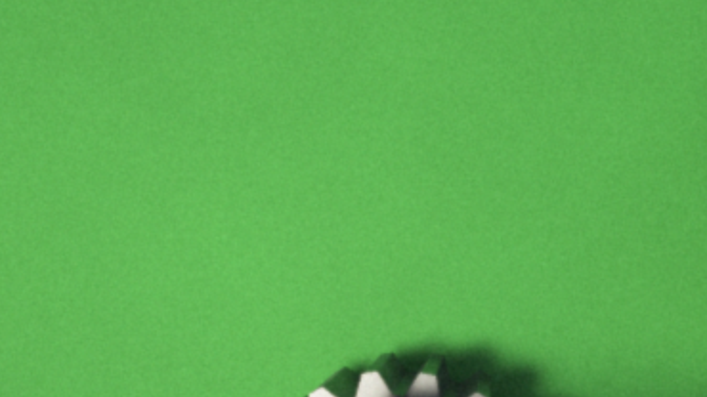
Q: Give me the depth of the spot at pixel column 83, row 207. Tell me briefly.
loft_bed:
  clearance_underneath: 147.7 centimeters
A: 14.3 centimeters, roughly.
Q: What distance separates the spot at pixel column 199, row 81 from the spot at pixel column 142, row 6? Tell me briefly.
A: Estimated: 1.8 centimeters.
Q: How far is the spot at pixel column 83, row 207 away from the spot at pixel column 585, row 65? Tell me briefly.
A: Roughly 10 centimeters.
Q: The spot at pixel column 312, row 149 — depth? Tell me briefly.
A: 13.3 centimeters from the camera.
